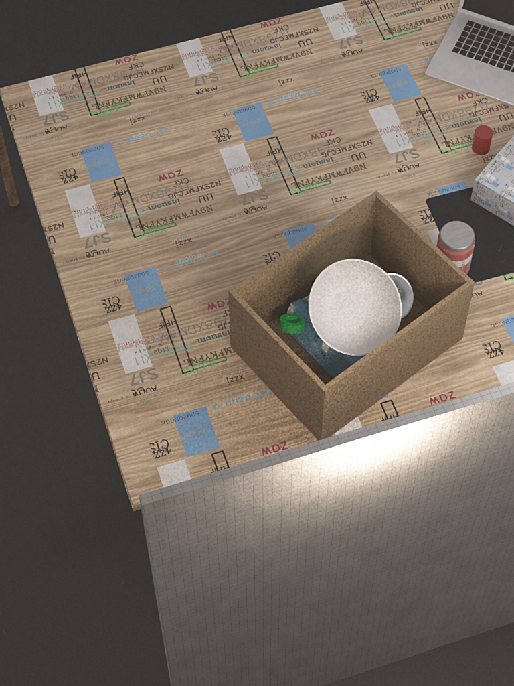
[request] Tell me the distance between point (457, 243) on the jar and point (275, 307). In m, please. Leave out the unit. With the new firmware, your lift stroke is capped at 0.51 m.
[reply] 0.41
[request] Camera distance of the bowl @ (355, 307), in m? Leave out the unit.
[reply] 3.06
